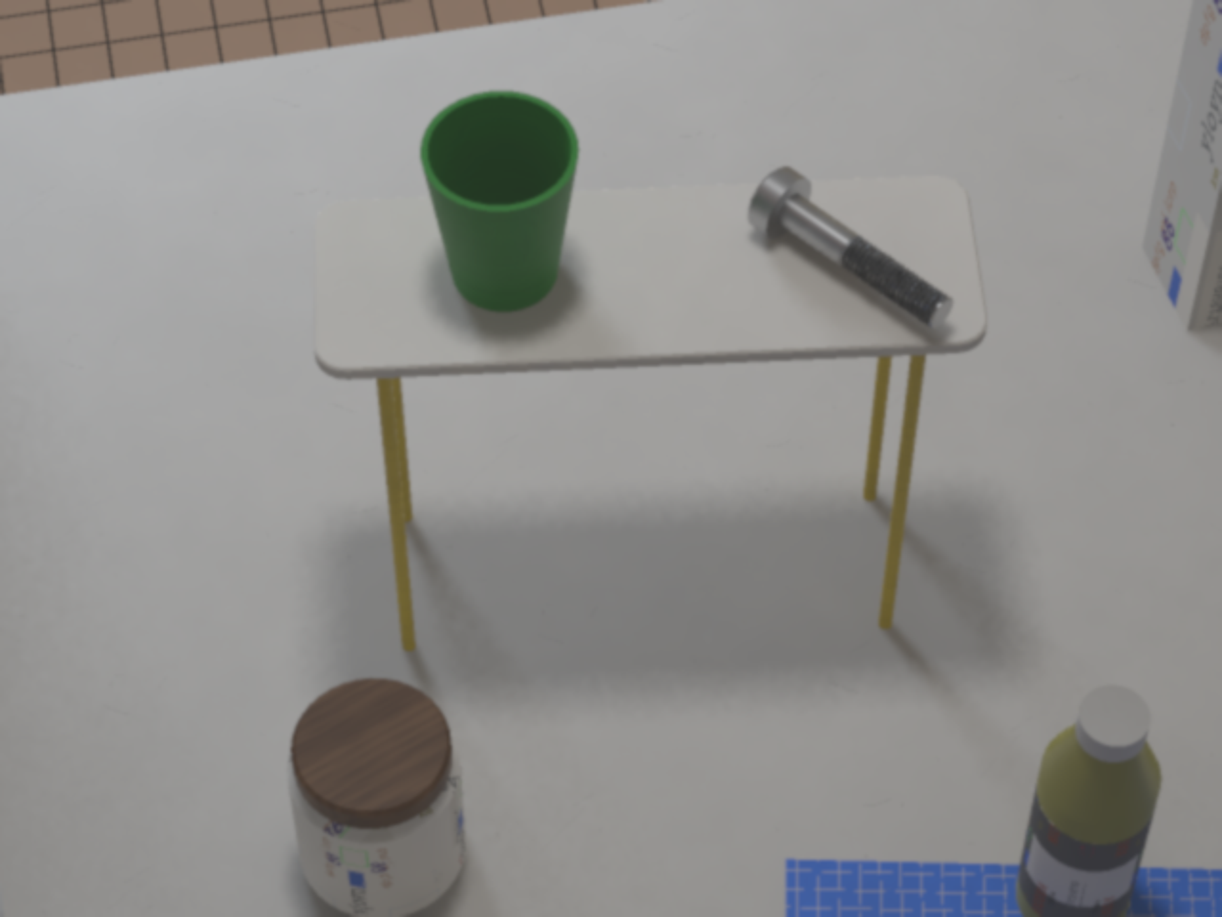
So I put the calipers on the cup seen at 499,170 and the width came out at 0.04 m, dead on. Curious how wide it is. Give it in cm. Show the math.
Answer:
Actual span ≈ 4.0 cm (given)
Answer: 4.0 cm
